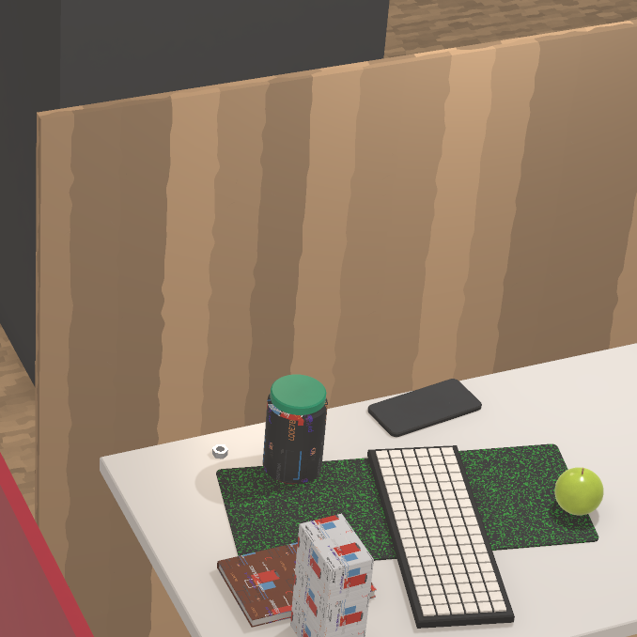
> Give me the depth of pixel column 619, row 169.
3.76 meters, roughly.
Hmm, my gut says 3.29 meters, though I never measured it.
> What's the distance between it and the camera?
3.76 meters, roughly.
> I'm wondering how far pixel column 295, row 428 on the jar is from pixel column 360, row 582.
Roughly 0.36 meters in a straight line.
